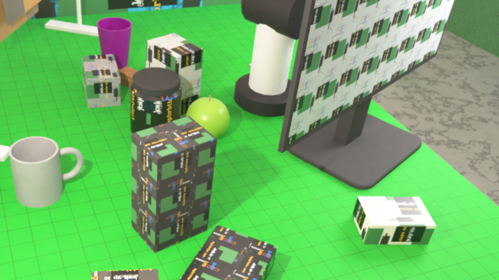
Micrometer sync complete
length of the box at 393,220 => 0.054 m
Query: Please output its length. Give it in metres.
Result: 0.054
